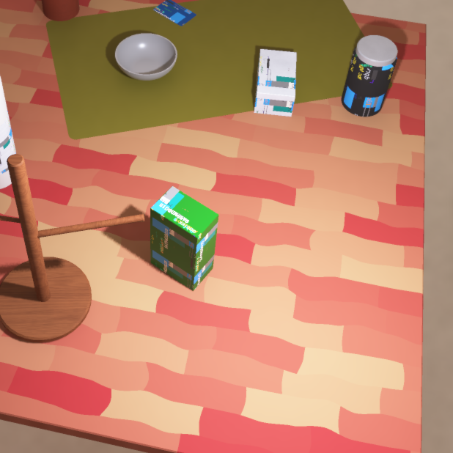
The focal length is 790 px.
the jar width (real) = 0.08 metres
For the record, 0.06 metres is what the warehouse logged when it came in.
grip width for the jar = 0.06 metres
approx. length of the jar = 0.12 metres
